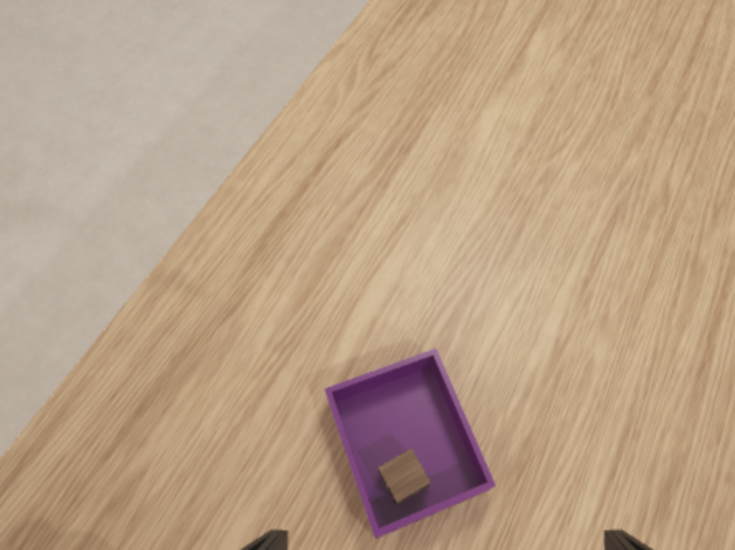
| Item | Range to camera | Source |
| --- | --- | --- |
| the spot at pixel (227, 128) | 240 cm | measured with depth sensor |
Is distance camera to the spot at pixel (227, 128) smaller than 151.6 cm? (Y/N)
N.
